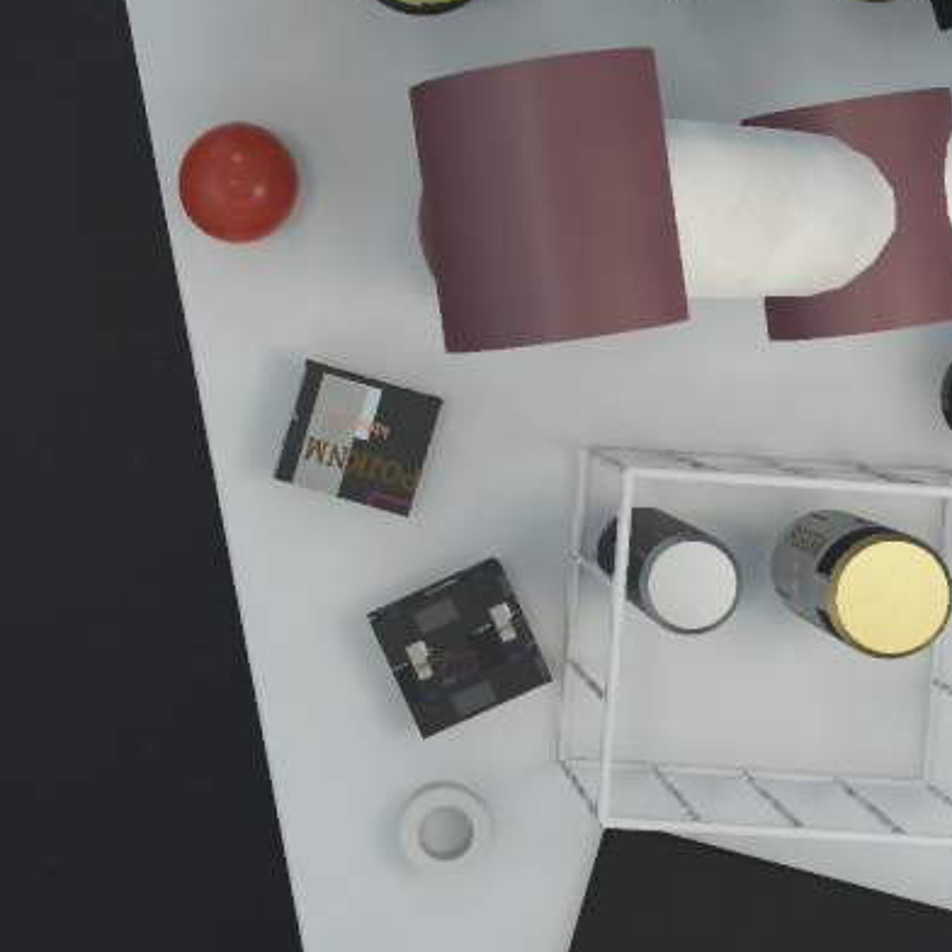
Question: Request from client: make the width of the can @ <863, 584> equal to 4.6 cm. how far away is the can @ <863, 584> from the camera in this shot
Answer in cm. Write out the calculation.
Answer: Physical size ≈ 6.1 cm
Edge pixels: (835, 634), (889, 527)
Size in pixels = √((889 − 835)² + (634 − 527)²) = 120 px
Focal length ≈ 2080 px
Depth = focal length × physical size / size in pixels = 2080 × 6.1 / 120 = 105.7 cm
